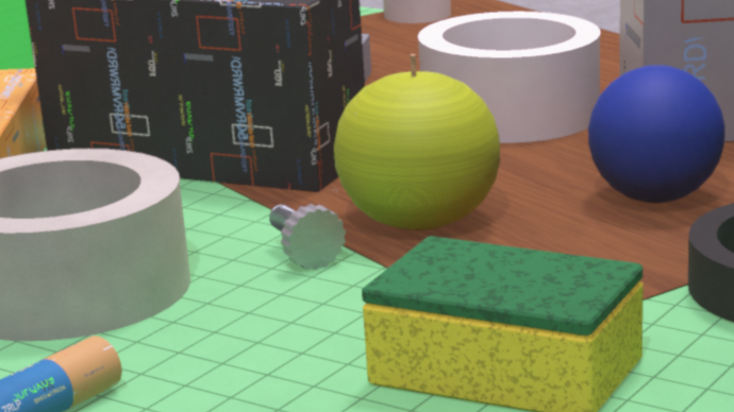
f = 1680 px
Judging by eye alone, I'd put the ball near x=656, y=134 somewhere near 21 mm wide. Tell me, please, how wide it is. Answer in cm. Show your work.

Depth ≈ 80.2 cm
Opposite edges: (588, 133), (723, 133)
Size in pixels = 723 - 588 = 135 px
True size = depth * size in pixels / focal length = 80.2 * 135 / 1680 = 6.4 cm
